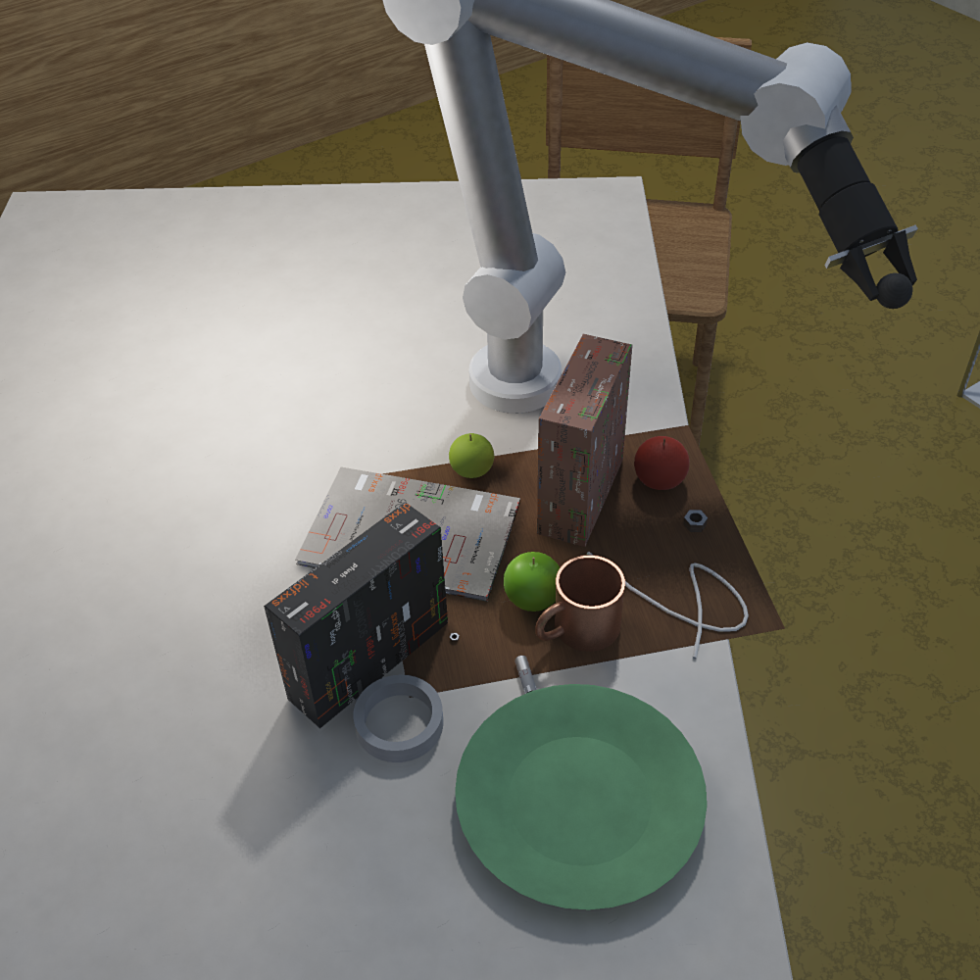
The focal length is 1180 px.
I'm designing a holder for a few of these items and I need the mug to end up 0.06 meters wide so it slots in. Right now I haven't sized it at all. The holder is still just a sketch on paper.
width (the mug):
0.08 meters
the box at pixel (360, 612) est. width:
0.23 meters
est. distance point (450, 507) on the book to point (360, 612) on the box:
0.31 meters
